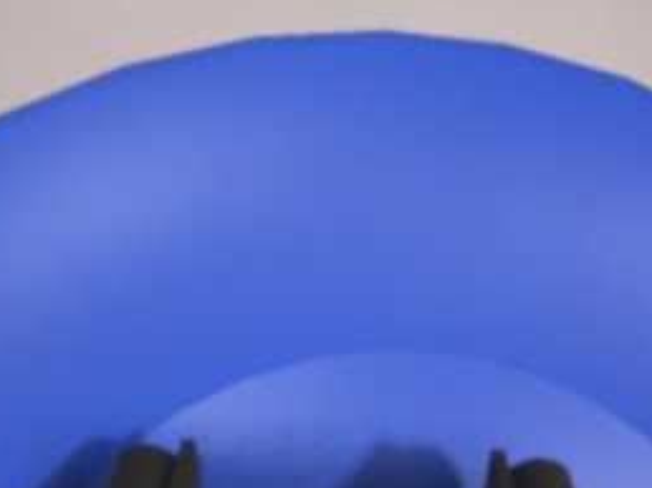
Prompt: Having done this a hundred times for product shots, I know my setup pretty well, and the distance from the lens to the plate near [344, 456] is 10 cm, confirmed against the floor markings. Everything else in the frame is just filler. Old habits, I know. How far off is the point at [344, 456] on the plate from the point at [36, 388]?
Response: It comes to 4.1 cm.

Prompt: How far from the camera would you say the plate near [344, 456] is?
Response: It's 10 cm away.

